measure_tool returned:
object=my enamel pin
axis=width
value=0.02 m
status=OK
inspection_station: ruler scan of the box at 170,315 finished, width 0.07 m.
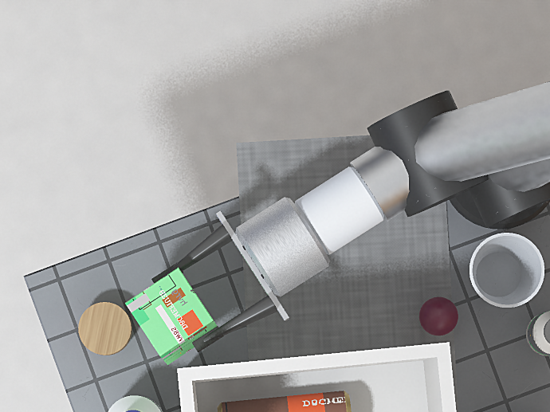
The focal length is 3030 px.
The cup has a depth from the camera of 3.53 m.
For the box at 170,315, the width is 0.07 m.
